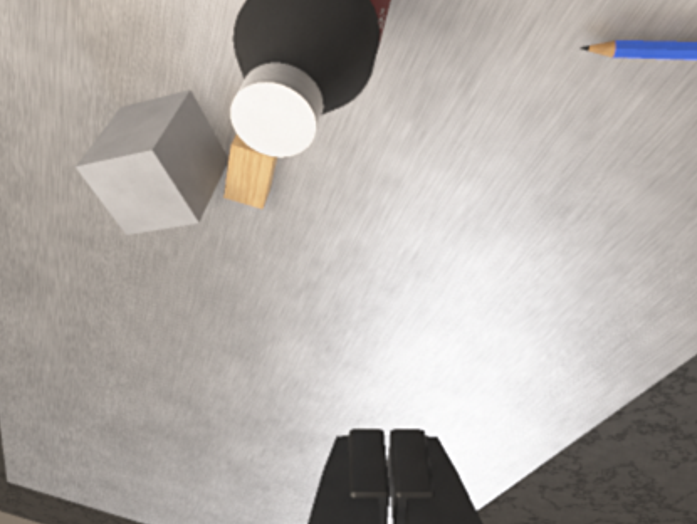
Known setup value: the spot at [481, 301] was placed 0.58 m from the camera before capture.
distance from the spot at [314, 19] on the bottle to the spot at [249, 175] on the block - 0.238 m
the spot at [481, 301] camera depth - 0.58 m
